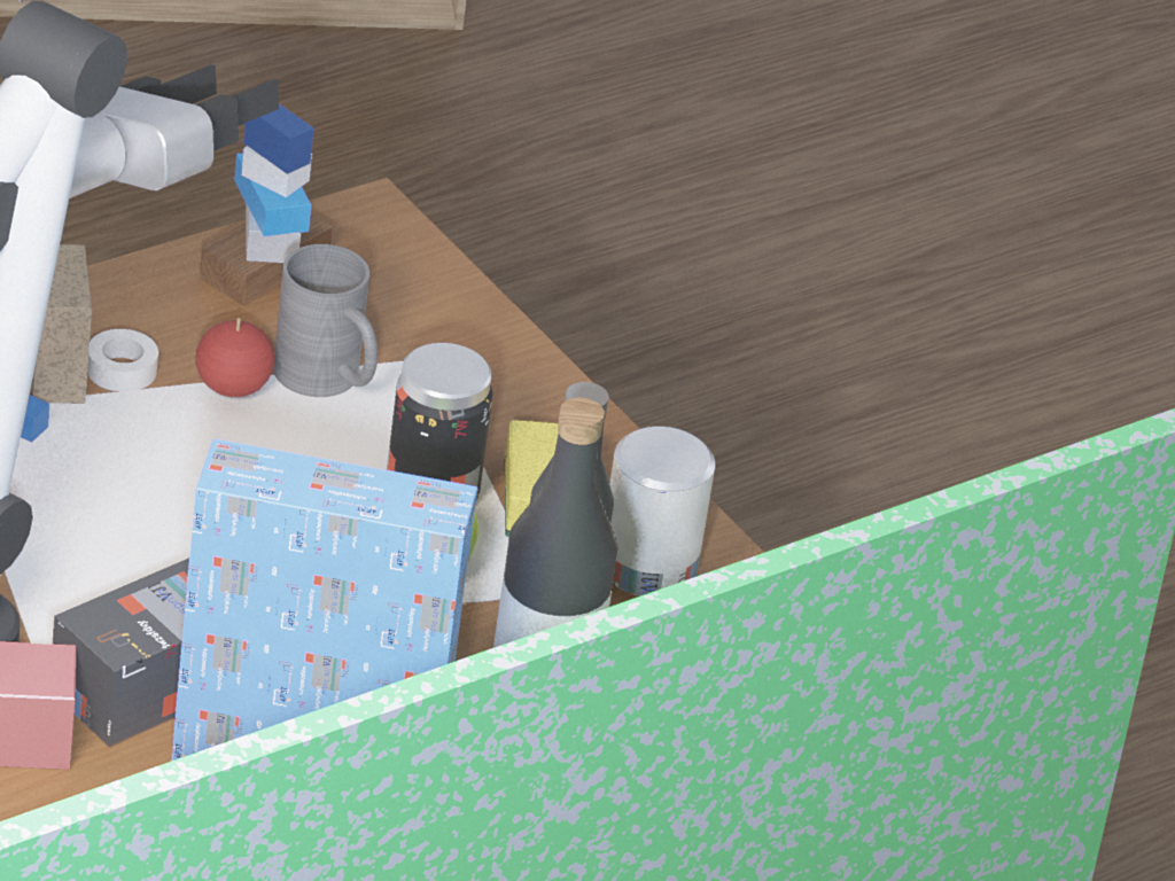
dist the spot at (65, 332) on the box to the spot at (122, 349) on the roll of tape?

0.1 m

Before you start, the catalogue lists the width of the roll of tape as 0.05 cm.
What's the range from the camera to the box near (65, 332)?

3.97 m

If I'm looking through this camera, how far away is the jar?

3.89 m

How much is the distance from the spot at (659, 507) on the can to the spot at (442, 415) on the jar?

0.18 m

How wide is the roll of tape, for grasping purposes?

0.05 cm can't be right. It looks like about 0.05 m.

